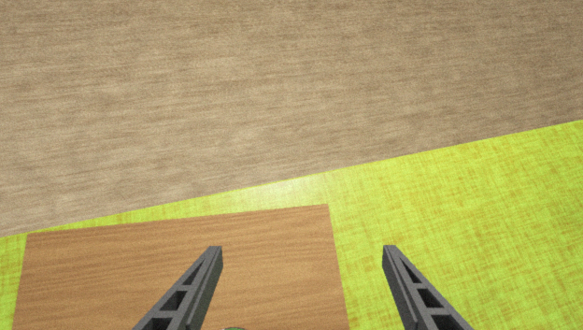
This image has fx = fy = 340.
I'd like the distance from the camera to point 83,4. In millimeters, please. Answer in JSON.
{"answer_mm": 1356}
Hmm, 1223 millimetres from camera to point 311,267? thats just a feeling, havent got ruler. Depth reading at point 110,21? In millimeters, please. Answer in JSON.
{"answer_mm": 1339}
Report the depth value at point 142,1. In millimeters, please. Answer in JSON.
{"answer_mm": 1397}
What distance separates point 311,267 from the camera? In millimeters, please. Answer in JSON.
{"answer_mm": 349}
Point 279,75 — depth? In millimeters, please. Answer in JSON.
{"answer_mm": 1339}
